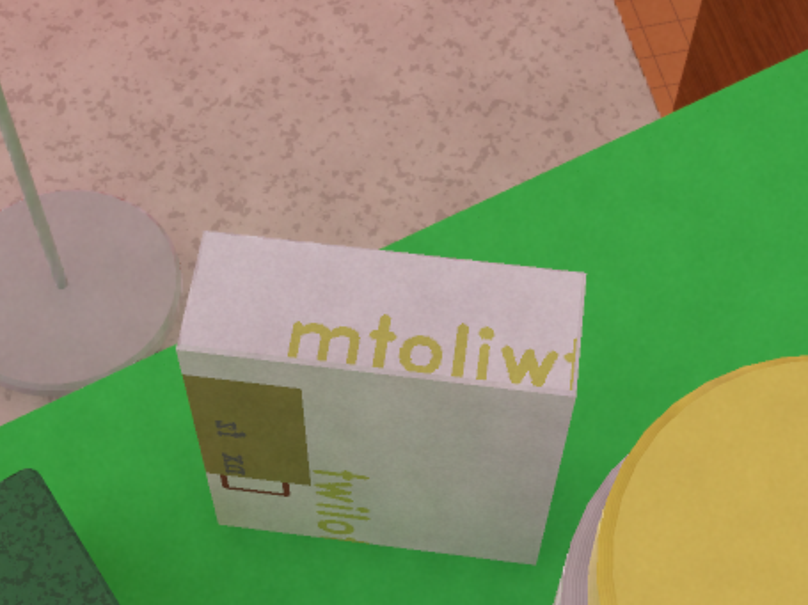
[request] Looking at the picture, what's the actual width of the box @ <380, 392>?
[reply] Around 7.4 centimetres
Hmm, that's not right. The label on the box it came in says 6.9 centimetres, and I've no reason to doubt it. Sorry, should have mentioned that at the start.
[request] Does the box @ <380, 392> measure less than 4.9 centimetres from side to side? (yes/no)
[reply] No
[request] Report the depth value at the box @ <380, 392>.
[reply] Around 26.5 centimetres
